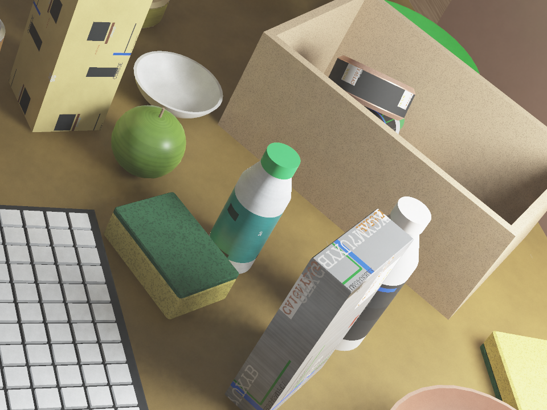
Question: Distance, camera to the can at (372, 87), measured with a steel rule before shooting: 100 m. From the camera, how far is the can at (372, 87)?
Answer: About 100.6 centimeters, going by the photo. Is 100 m a typo?

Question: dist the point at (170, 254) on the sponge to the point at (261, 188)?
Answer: ~9.1 centimeters

